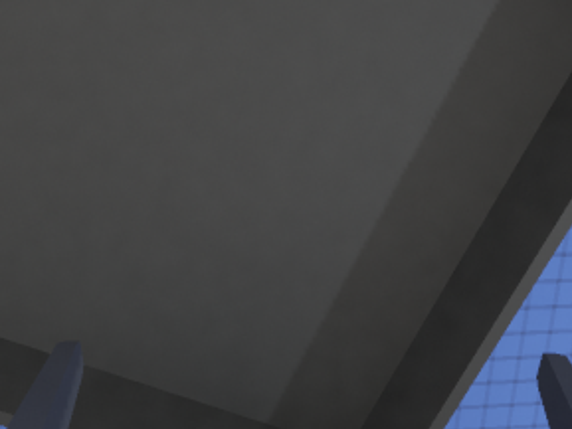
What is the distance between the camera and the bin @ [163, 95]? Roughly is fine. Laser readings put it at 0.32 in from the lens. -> About 13 in, going by the photo. Is 0.32 in a typo?
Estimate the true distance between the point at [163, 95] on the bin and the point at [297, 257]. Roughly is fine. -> 4 in.
